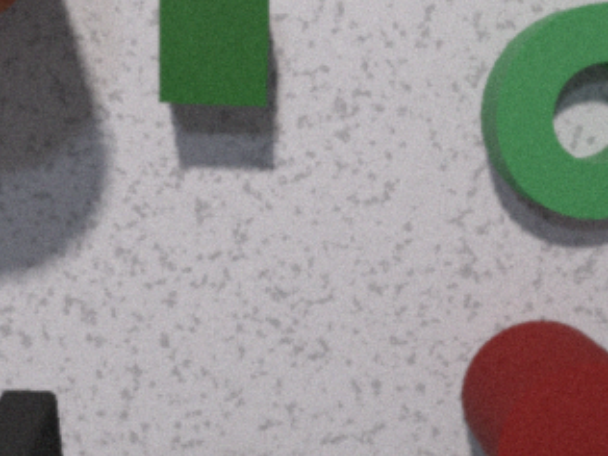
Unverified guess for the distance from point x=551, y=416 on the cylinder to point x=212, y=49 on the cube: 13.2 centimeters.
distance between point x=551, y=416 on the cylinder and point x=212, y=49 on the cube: 15.2 centimeters
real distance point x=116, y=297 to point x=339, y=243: 8.1 centimeters
